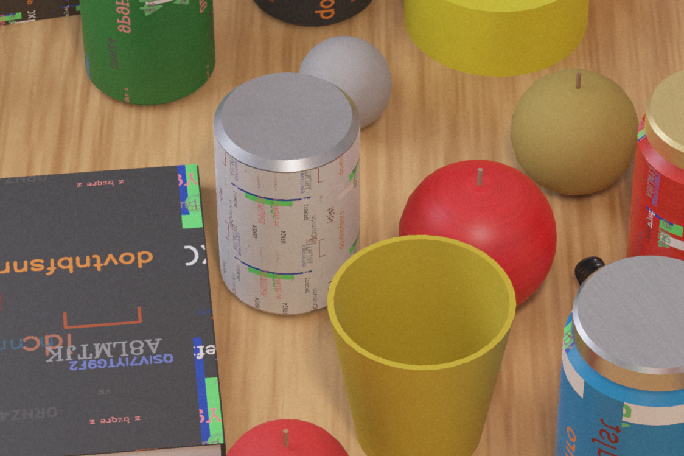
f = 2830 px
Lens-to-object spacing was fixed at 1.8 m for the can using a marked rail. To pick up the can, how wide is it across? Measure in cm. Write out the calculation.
Depth ~ 180.0 cm, as given
Edges: (216, 193), (359, 193)
Apparent span = 359 - 216 = 143 px
Physical span = depth * apparent span / focal length = 180.0 * 143 / 2830 = 9.1 cm
